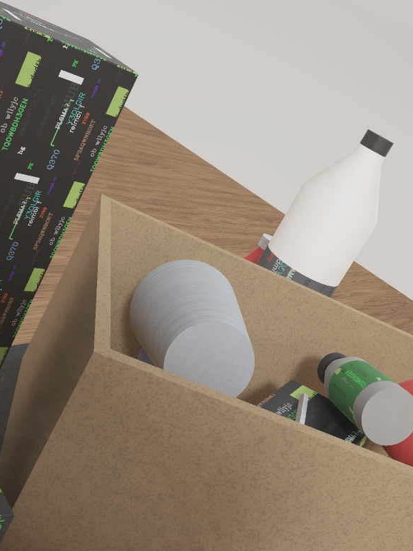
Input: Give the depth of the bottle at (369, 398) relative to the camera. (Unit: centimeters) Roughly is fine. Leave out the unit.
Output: 49
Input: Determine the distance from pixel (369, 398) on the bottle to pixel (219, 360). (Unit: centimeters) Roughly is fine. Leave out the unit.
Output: 11
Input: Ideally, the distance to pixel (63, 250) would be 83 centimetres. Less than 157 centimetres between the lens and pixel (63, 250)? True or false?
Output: False
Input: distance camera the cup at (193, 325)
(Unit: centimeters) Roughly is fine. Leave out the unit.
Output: 44
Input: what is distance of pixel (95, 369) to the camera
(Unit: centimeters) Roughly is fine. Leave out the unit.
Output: 34
